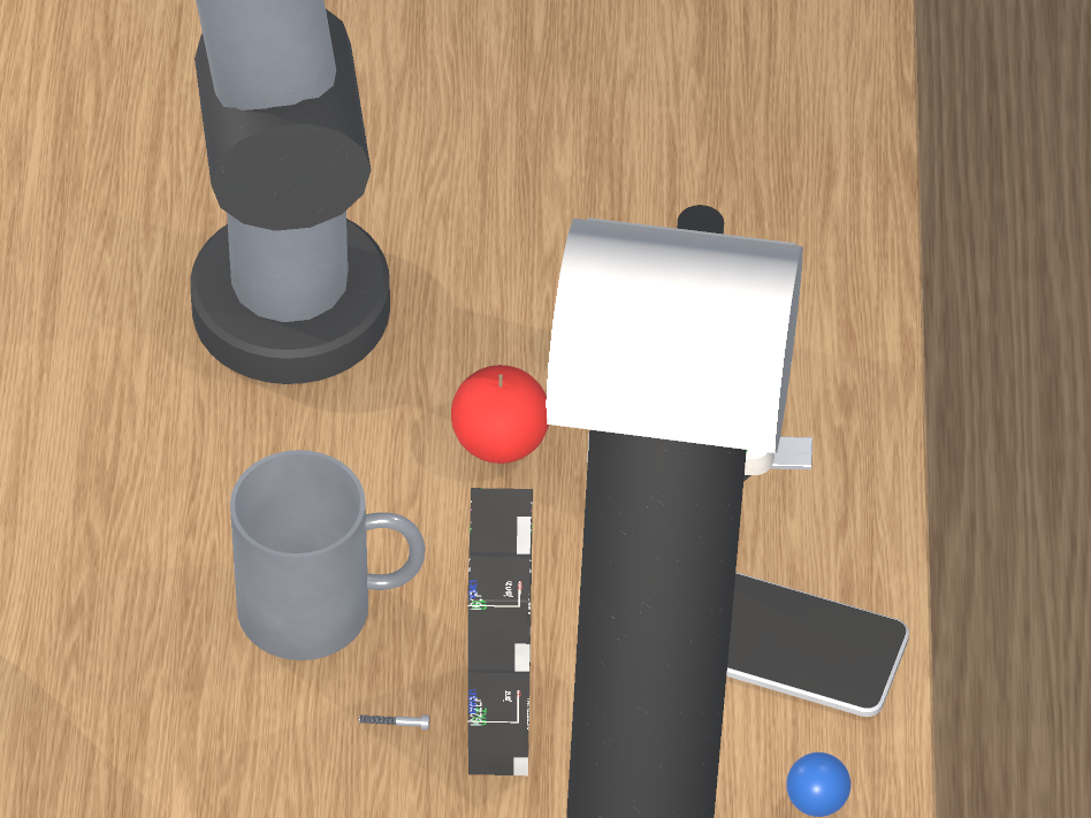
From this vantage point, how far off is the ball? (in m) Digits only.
2.97
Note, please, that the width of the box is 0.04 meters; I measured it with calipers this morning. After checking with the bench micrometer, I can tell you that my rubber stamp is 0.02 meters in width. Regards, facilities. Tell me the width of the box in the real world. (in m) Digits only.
0.04
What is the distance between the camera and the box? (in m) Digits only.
3.12
